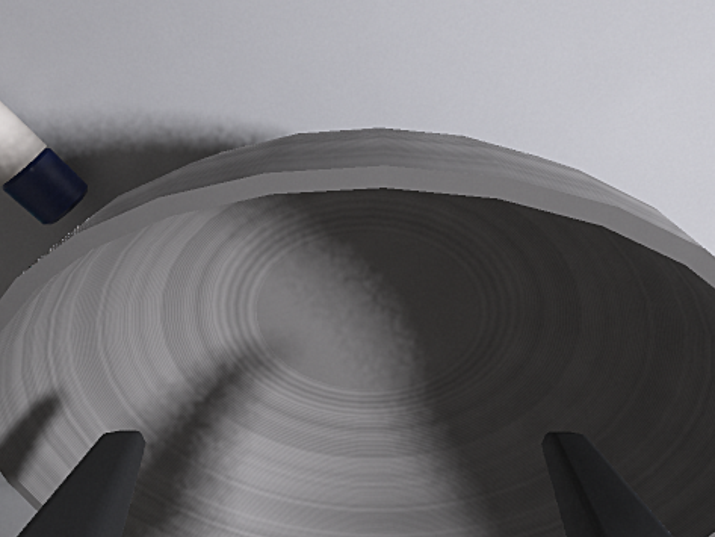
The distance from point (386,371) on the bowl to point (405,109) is 0.088 m.
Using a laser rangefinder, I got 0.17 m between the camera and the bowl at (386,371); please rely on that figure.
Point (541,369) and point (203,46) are 0.123 m apart.
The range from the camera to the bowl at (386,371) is 0.17 m.
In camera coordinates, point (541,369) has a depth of 0.155 m.
